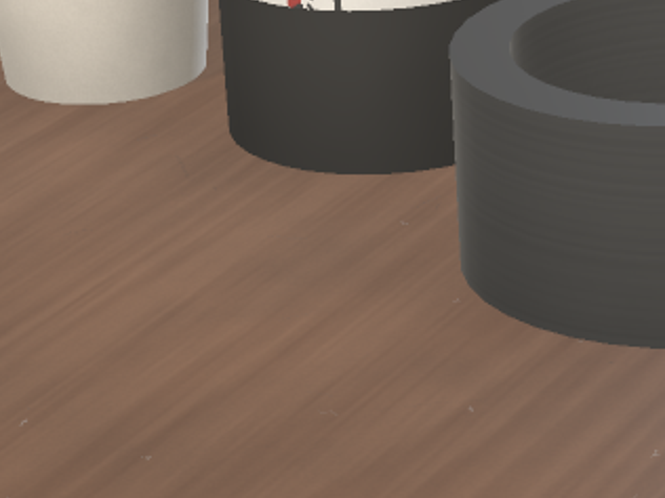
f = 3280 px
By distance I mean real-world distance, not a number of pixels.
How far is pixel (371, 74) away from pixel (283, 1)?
0.026 metres
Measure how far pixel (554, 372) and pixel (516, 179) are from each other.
0.041 metres
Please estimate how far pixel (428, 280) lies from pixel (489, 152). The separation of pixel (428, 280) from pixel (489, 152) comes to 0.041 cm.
That 0.041 cm doesn't fit this picture. I'd estimate 0.041 metres.
